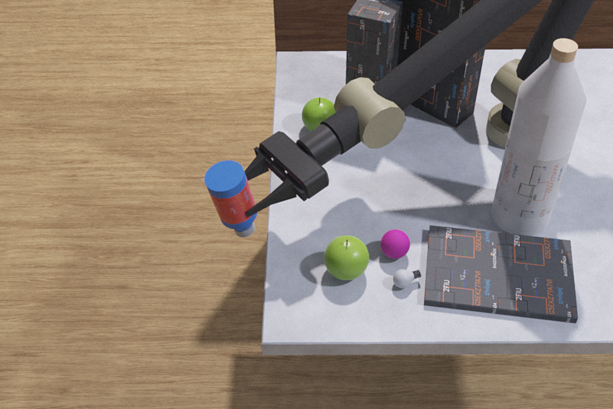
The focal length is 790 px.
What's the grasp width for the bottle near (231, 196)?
0.052 m
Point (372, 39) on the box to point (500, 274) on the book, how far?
0.422 m
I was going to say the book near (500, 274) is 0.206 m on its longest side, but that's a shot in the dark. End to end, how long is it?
0.207 m
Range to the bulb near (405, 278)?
1.096 m
